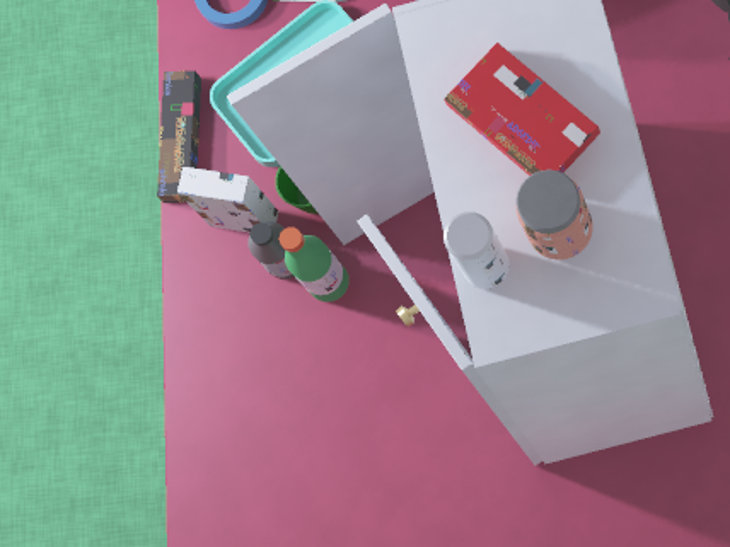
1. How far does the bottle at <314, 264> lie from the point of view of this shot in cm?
Its depth is about 301 cm.
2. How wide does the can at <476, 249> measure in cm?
My estimate is 5 cm.
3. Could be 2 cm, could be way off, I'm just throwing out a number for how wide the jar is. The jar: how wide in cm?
Approximately 7 cm.
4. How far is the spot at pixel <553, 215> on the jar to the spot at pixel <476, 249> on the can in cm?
~9 cm
